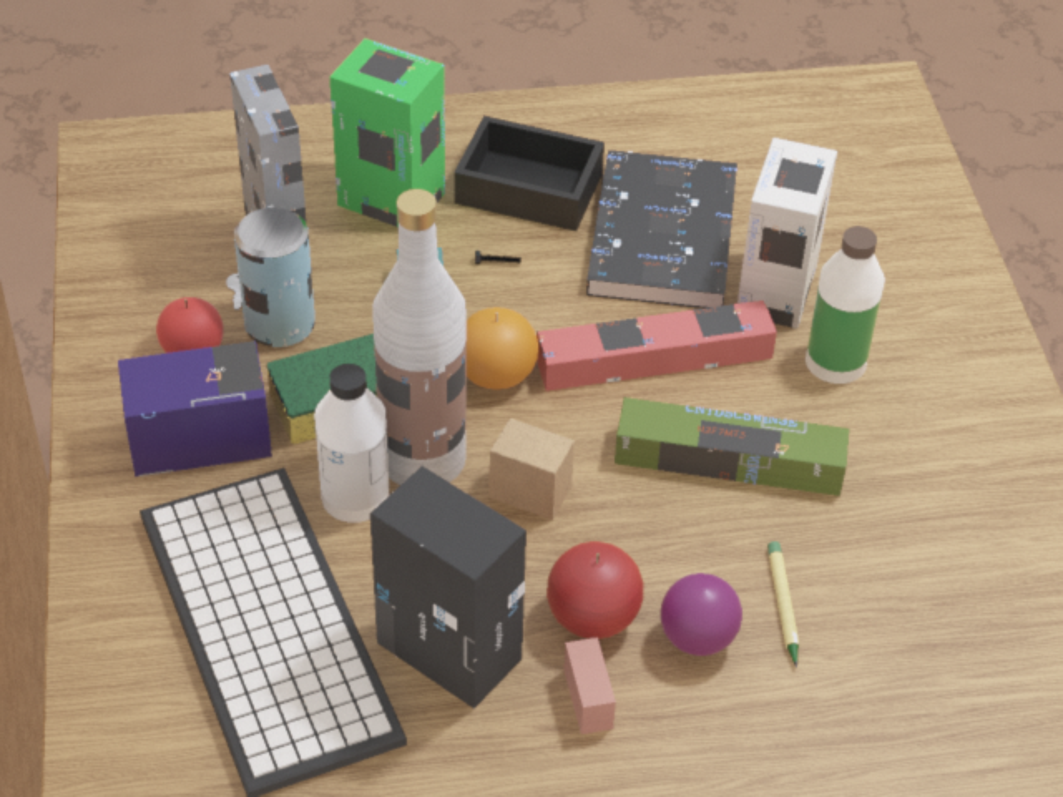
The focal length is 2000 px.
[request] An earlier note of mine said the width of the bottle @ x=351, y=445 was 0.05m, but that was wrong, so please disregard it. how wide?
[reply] I'd put it at 0.06m.
